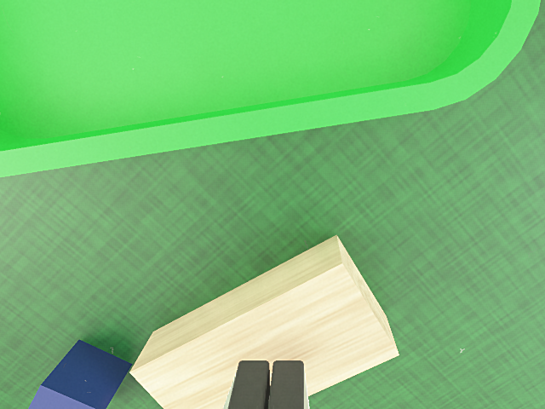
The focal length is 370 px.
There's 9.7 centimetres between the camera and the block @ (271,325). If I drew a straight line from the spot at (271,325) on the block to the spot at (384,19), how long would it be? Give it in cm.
8
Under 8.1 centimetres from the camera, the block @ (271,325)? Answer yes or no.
no
